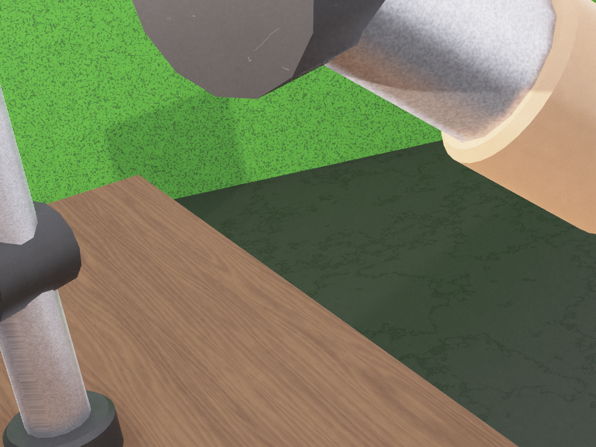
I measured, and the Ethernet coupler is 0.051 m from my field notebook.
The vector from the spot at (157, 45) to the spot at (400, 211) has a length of 2.868 m.
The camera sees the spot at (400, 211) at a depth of 3.138 m.
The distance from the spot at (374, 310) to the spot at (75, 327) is 1.657 m.
